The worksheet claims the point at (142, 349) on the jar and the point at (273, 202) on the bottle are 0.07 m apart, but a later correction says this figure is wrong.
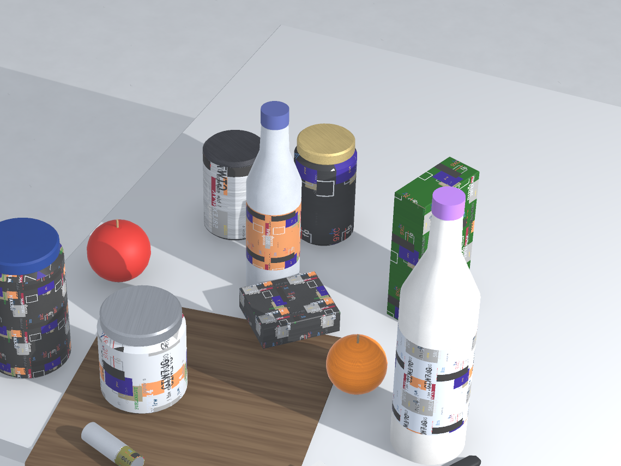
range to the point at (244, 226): 1.98 m
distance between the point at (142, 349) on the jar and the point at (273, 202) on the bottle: 0.24 m
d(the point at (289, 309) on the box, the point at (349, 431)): 0.17 m
